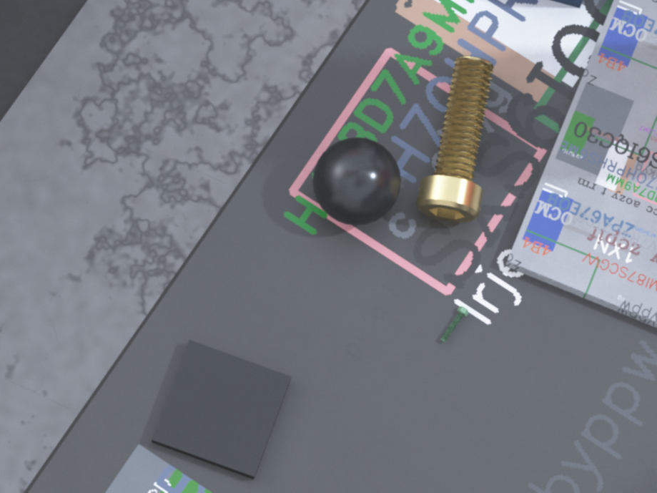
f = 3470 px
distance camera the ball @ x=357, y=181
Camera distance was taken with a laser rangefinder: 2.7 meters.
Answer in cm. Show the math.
Distance = 270.0 cm (from the question)
No estimate is needed, so the answer is 270.0 cm.
